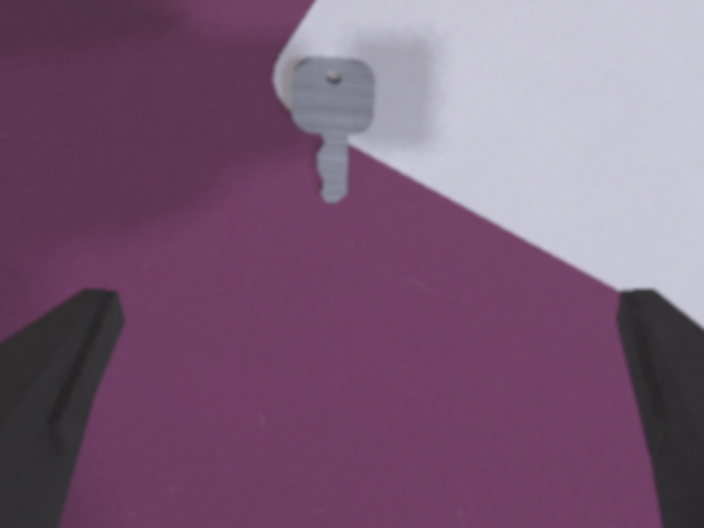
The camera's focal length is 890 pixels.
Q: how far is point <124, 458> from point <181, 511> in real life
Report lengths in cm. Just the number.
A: 3.5
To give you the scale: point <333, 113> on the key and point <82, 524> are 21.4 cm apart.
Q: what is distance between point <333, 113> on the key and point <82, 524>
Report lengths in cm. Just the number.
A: 21.4
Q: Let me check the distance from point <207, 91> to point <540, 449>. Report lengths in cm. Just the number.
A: 17.7
